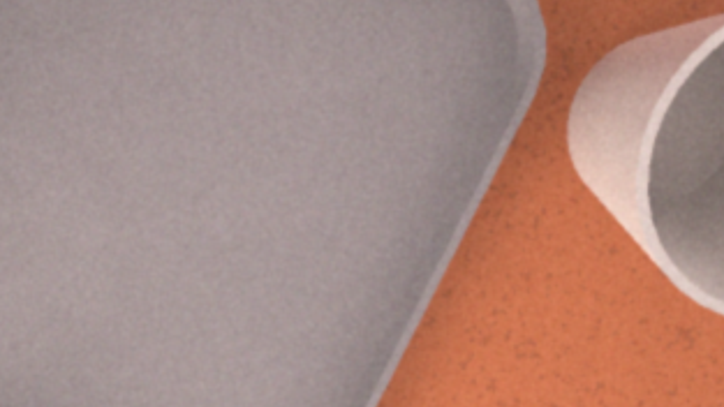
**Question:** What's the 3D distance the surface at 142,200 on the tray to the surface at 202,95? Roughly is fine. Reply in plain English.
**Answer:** The surface at 142,200 on the tray and the surface at 202,95 are 4 cm apart.

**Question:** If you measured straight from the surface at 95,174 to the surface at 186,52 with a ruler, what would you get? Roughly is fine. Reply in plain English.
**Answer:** Between the surface at 95,174 and the surface at 186,52, the distance is 5 cm.

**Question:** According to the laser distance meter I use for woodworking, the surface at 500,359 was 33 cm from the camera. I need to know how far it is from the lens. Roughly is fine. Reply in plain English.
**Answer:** The camera sees the surface at 500,359 at a depth of 33 cm.

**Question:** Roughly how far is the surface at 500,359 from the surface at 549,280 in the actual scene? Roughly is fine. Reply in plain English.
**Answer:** The distance from the surface at 500,359 to the surface at 549,280 is 3 cm.

